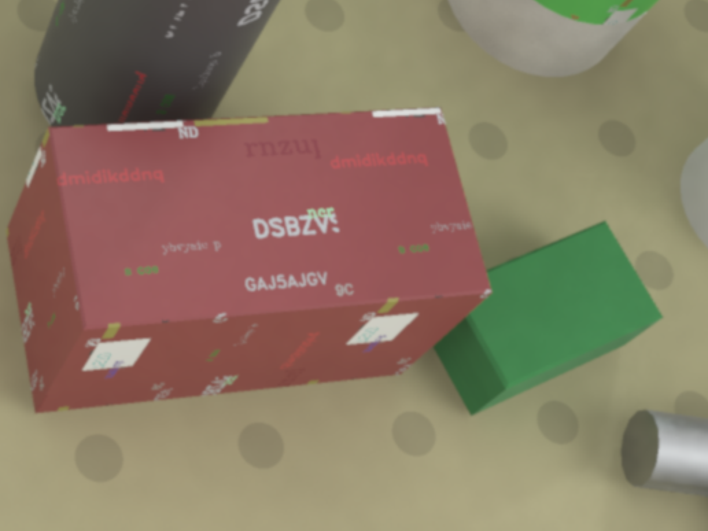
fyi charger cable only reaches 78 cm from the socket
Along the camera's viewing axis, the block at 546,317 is 57.3 cm out.
